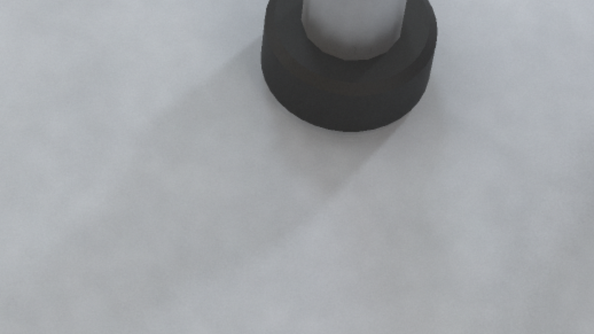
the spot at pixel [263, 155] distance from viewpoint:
1.051 m
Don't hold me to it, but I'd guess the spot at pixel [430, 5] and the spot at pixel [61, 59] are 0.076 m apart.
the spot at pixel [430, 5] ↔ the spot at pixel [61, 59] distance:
0.165 m
